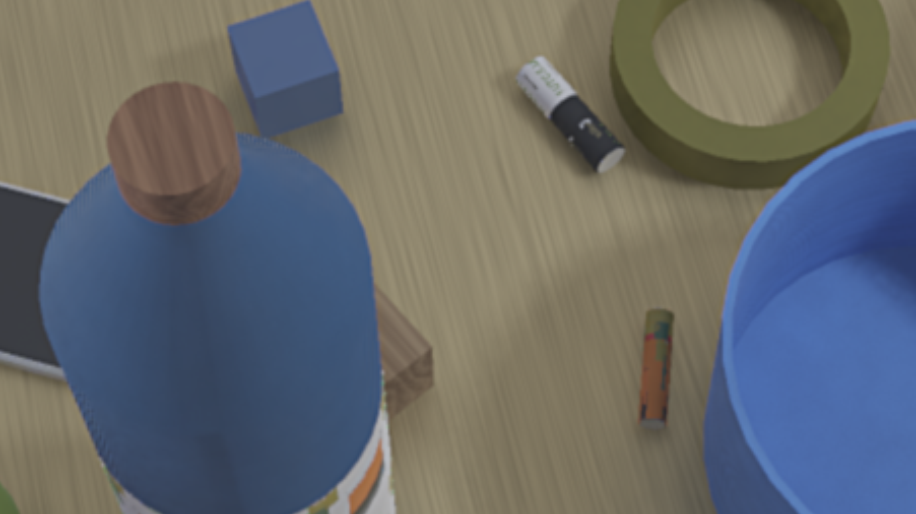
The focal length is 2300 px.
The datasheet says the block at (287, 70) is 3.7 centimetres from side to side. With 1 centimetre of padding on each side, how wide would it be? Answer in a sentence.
That would be 5.7 centimetres.
